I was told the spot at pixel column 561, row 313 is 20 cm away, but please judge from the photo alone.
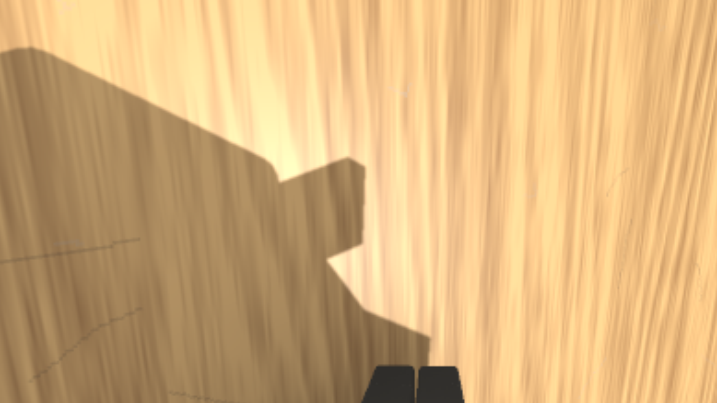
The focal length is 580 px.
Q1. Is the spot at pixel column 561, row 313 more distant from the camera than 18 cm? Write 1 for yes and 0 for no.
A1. 0

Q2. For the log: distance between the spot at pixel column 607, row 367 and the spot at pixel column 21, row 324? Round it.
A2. ~14 cm.

